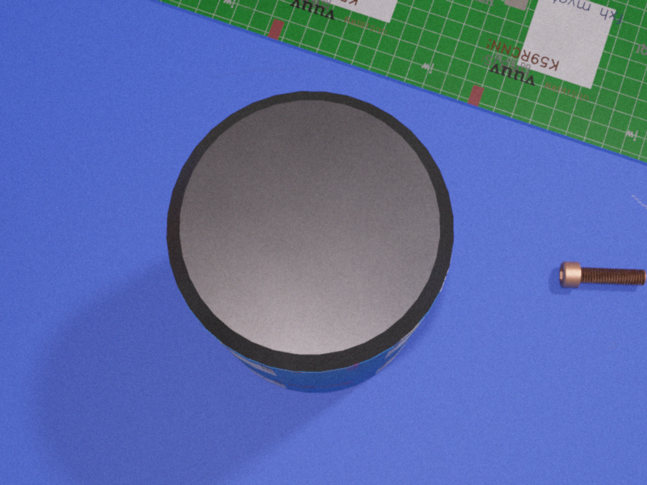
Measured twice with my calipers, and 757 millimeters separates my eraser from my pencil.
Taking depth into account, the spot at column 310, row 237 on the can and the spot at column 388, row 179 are 25 millimeters apart.
